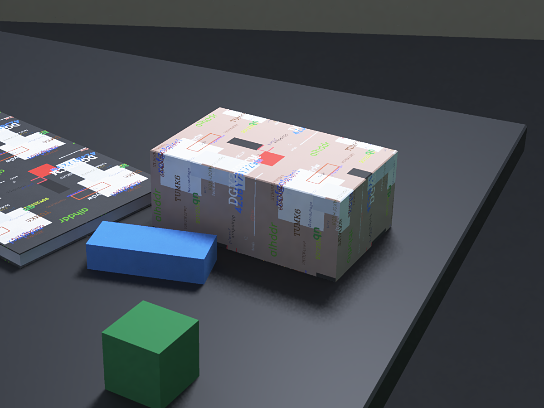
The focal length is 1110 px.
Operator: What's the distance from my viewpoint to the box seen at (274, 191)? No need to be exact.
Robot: Roughly 0.79 m from the viewpoint.
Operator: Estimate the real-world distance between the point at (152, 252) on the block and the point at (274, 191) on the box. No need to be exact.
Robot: I'd say 0.1 m.
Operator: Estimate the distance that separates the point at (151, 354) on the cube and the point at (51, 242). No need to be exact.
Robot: My estimate is 0.21 m.
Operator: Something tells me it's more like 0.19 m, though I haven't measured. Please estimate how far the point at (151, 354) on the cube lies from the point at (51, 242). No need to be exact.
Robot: Close to 0.21 m.
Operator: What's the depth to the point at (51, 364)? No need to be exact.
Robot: Roughly 0.7 m.
